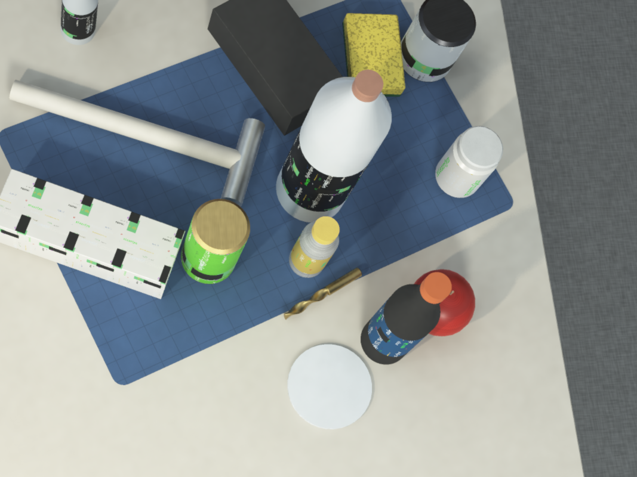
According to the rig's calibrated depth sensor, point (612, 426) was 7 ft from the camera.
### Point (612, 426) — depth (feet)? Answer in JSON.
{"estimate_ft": 7}

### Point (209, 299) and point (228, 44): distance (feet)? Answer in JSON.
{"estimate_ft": 1}

